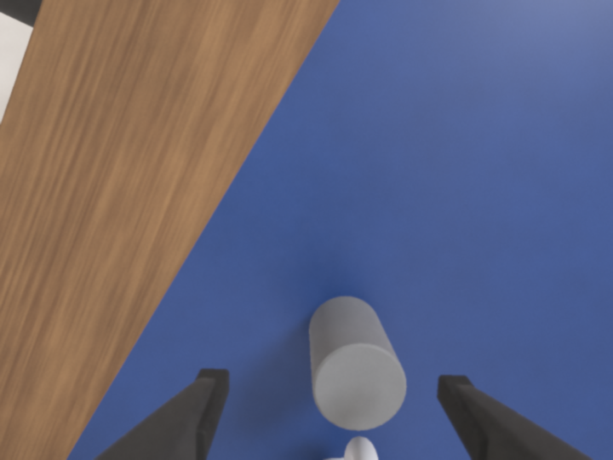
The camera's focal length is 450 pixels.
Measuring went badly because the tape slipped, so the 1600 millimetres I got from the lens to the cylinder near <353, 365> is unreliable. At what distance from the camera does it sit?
162 millimetres

